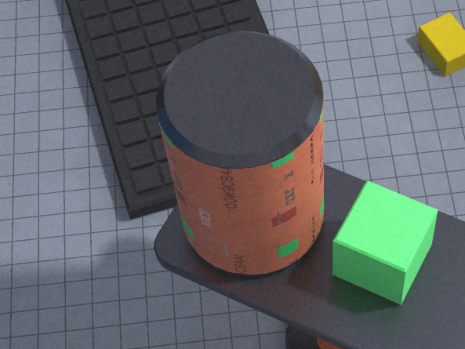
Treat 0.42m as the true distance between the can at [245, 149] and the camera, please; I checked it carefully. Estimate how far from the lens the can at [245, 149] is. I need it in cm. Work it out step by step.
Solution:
Distance from the camera ≈ 42.0 cm (your figure)
There's nothing to calculate: the depth is 42.0 cm.
